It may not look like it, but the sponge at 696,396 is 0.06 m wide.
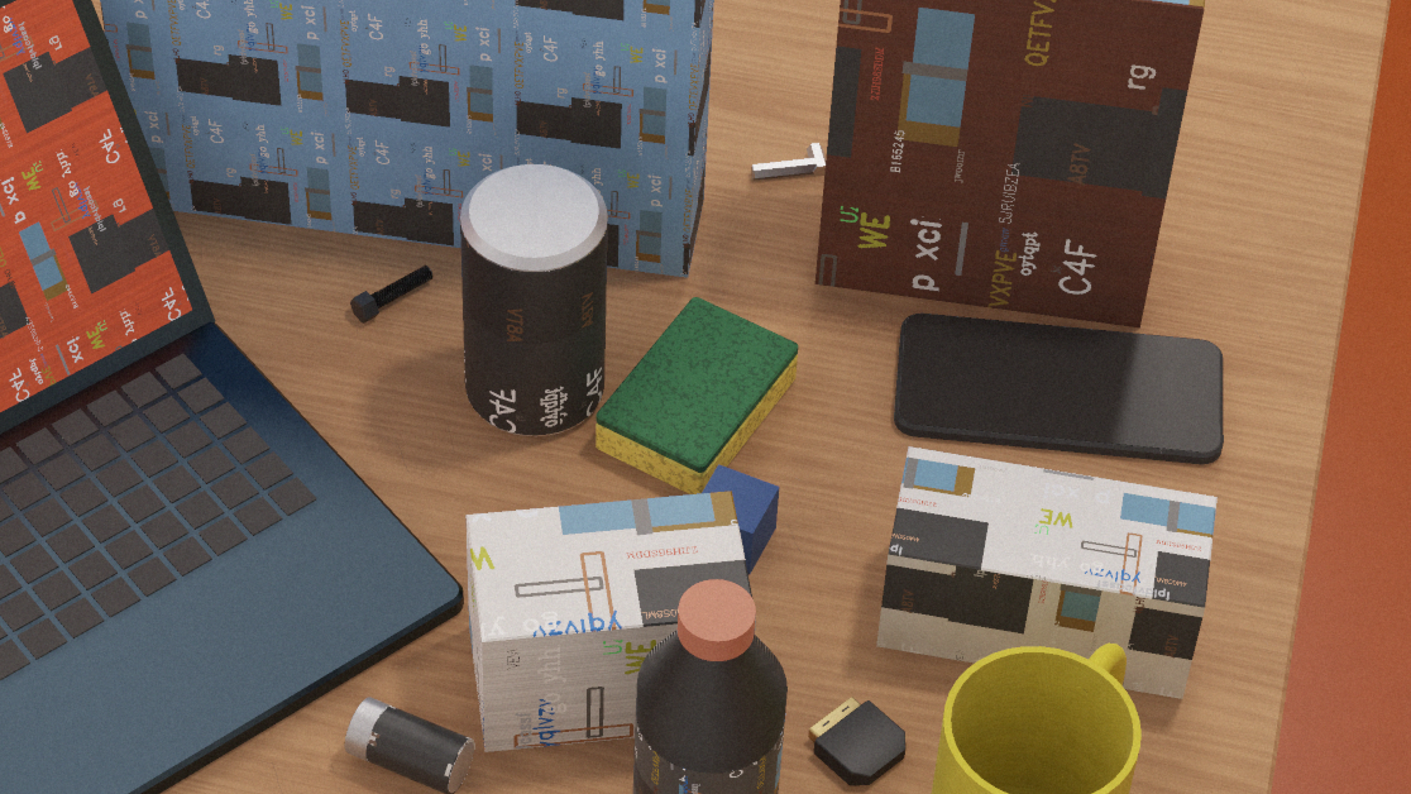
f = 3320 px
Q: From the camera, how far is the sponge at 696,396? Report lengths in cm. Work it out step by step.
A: Actual size = 6.0 cm, as given
Edges: (645, 355), (748, 436)
Size in the image = sqrt((748 - 645)^2 + (436 - 355)^2) = 131 px
Depth = focal length * actual size / size in the image = 3320 * 6.0 / 131 = 152.1 cm
